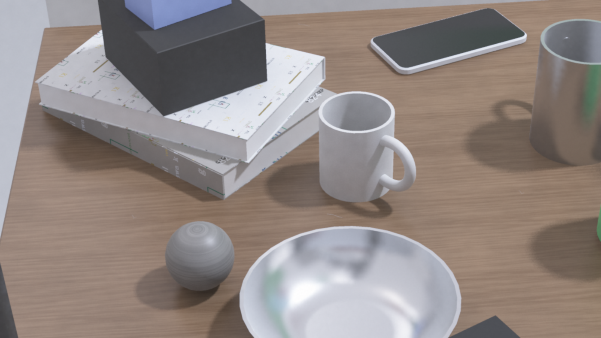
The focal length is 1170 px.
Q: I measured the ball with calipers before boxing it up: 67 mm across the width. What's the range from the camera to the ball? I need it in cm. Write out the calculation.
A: Actual span = 6.7 cm (given)
Opposite edges: (175, 280), (224, 231)
Apparent span = √((224 - 175)² + (280 - 231)²) = 69 px
Distance = focal length · actual span / apparent span = 1170 · 6.7 / 69 = 113.6 cm
